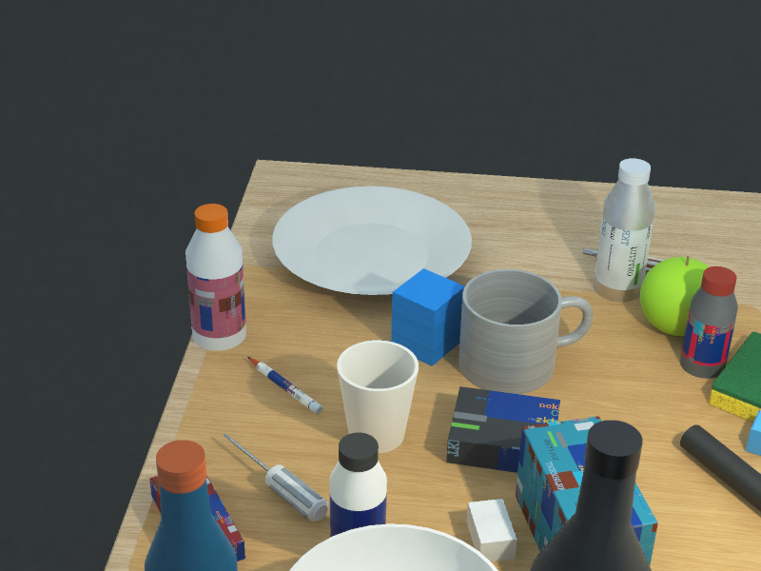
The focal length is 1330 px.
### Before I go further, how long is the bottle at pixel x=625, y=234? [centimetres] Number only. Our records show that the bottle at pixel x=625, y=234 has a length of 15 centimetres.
15

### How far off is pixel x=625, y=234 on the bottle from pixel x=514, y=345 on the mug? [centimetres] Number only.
19.3

